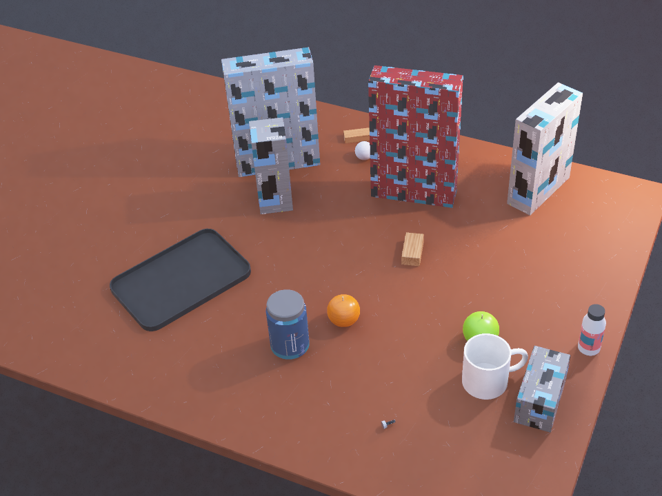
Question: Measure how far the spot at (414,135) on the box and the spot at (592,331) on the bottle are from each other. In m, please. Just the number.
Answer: 0.54

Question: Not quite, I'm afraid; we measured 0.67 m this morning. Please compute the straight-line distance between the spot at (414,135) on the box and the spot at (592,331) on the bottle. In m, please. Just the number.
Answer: 0.67

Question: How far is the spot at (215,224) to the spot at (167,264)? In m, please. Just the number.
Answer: 0.18

